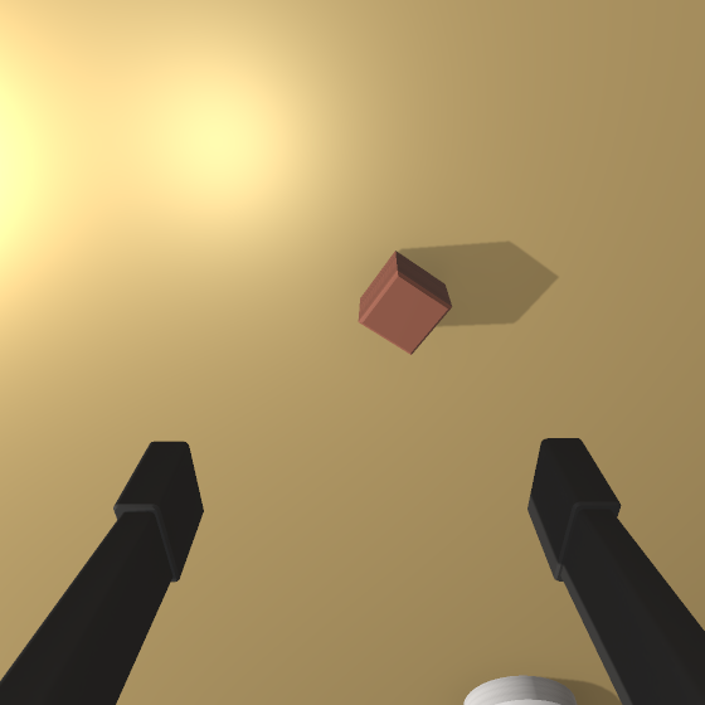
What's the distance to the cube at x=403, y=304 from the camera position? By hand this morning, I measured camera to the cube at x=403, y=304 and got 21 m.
That 21 m doesn't fit this picture. I'd estimate 20.8cm.
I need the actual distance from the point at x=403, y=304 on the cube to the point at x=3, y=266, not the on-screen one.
19.1cm
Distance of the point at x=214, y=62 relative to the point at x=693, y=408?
27.9cm
